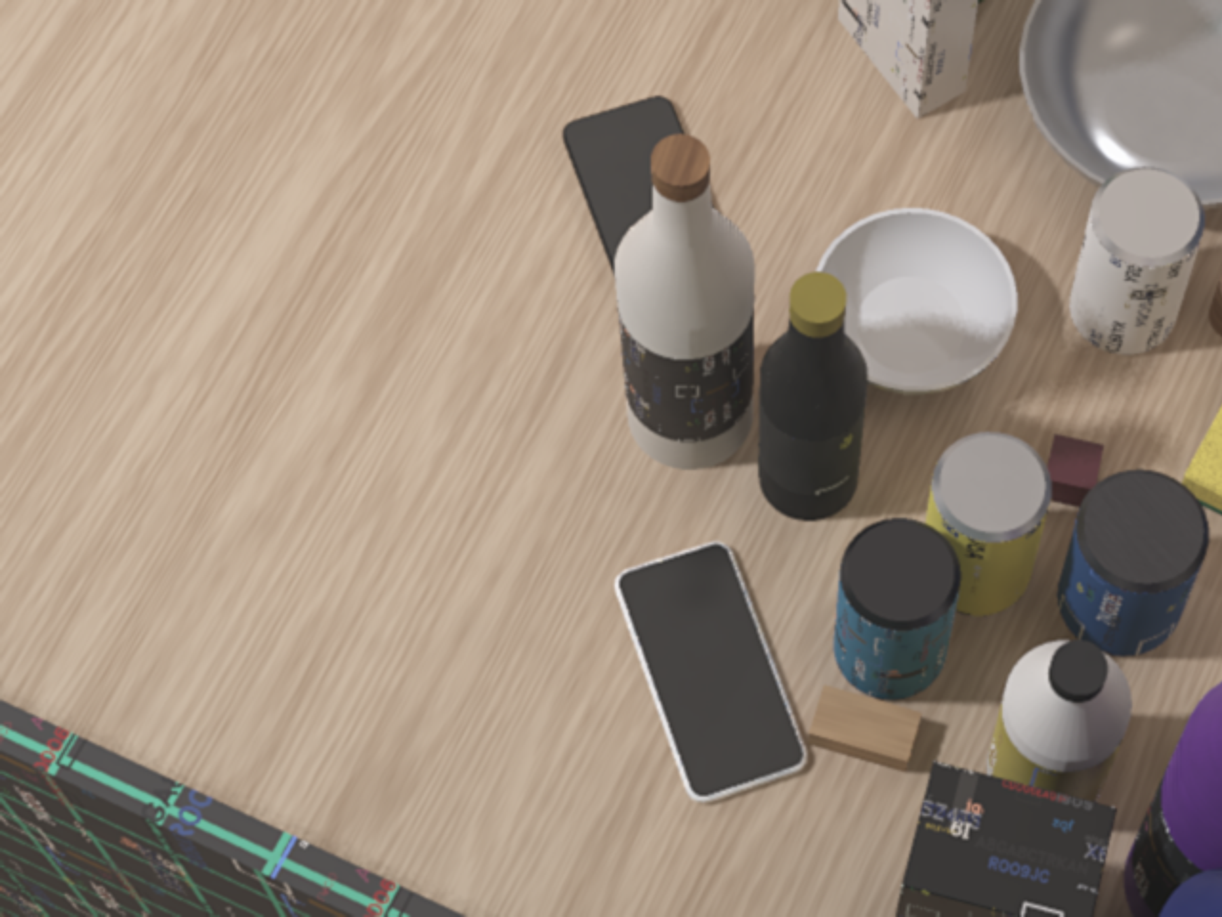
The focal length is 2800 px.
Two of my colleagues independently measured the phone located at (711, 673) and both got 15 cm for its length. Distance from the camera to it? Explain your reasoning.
Real size ≈ 15.0 cm (from the question)
Endpoints: (670, 556), (752, 788)
Size in the image = √((752 - 670)² + (788 - 556)²) = 246 px
Distance = focal length · real size / size in the image = 2800 · 15.0 / 246 = 170.7 cm
